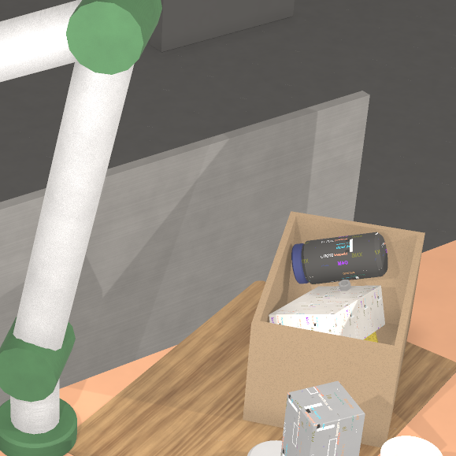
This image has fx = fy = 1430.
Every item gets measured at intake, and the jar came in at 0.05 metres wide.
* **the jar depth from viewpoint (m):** 1.68
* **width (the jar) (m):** 0.05
